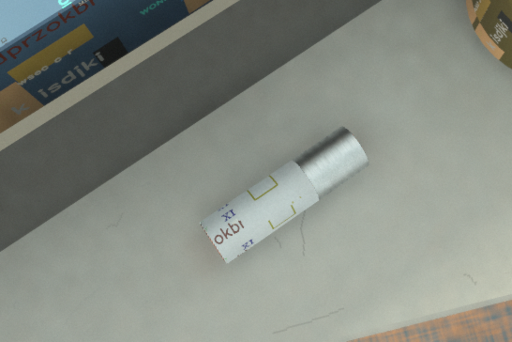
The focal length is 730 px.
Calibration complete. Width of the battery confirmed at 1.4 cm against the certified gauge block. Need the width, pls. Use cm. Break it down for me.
True span = 1.4 cm (from the question)
There's nothing to calculate: the width is 1.4 cm.
